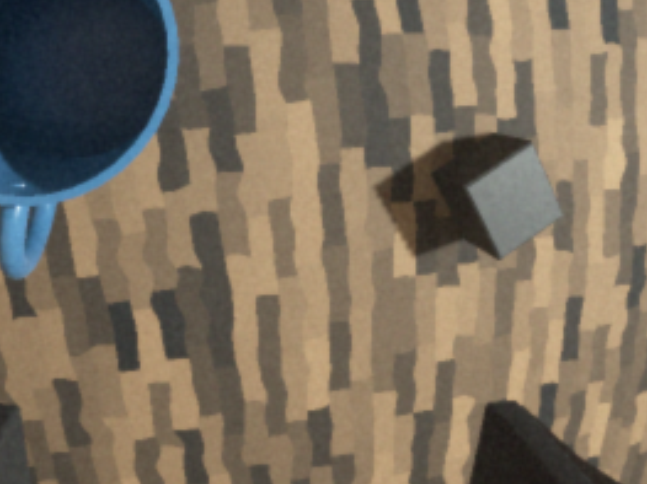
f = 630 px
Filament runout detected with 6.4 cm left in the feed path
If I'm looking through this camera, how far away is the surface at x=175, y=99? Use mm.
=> 272 millimetres.
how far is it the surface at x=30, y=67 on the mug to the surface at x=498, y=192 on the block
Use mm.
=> The distance is about 212 millimetres.
